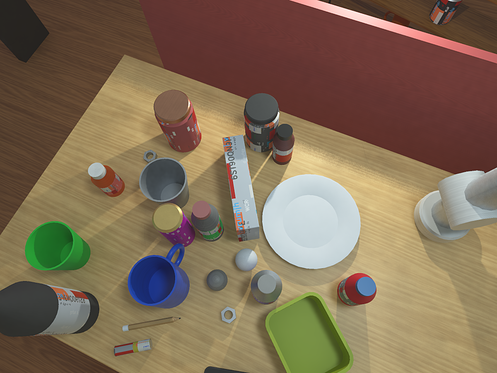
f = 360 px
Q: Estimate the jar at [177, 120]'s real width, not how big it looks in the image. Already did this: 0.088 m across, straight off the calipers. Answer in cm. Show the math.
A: Actual span ≈ 8.8 cm (given)
Answer: 8.8 cm
